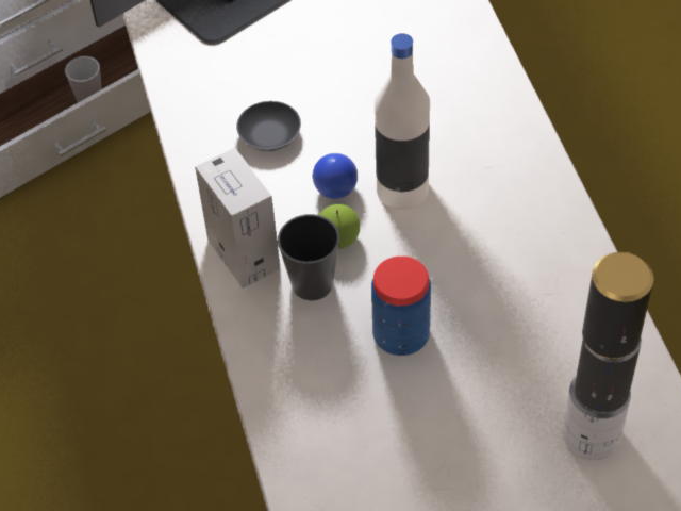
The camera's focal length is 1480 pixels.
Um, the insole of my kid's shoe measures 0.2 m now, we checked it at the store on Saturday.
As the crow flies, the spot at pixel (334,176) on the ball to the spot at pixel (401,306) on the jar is 0.3 m.
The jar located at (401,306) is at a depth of 1.9 m.
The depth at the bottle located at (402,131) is 2 m.
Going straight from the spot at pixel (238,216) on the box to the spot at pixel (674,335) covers 1.1 m.
